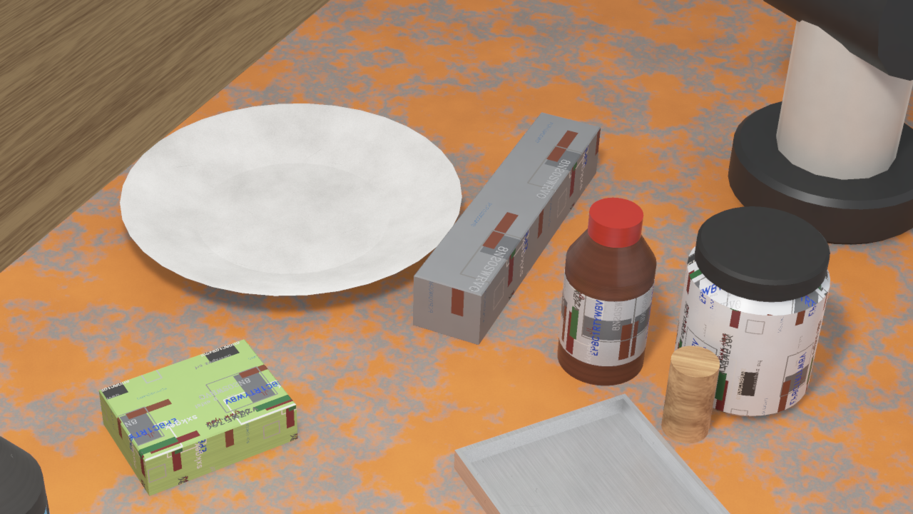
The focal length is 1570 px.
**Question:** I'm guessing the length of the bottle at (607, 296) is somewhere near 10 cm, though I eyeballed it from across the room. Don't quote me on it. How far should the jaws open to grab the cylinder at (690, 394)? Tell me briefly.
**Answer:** Just about 2.5 cm.

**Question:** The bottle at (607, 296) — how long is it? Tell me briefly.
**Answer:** Roughly 11.2 cm at its longest.

